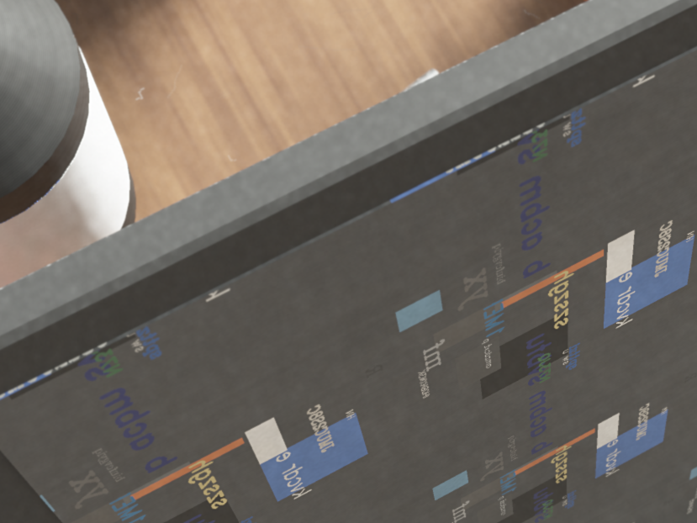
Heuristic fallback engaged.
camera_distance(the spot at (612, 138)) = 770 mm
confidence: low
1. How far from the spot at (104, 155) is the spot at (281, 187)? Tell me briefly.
Just about 169 mm.
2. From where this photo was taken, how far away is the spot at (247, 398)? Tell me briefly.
It's 174 mm away.
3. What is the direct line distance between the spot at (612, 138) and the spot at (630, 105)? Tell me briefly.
Approximately 6 mm.
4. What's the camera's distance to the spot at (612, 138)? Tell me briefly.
Roughly 169 mm from the viewpoint.
